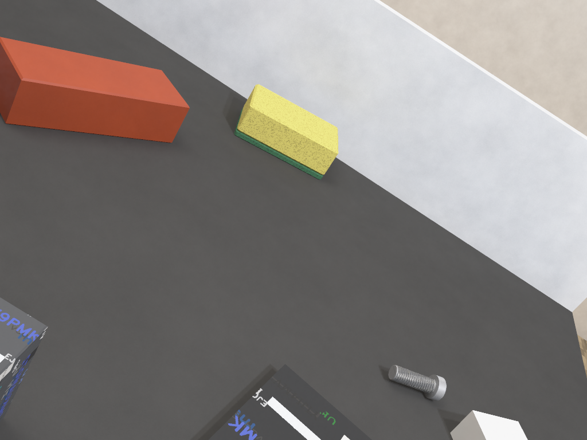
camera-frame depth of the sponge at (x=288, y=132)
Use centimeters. ~70.7 centimetres
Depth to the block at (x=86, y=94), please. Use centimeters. ~54.1 centimetres
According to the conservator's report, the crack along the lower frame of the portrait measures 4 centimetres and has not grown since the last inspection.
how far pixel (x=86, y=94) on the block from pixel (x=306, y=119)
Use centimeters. ~27 centimetres
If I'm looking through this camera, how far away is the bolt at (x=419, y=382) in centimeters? ~51.3 centimetres
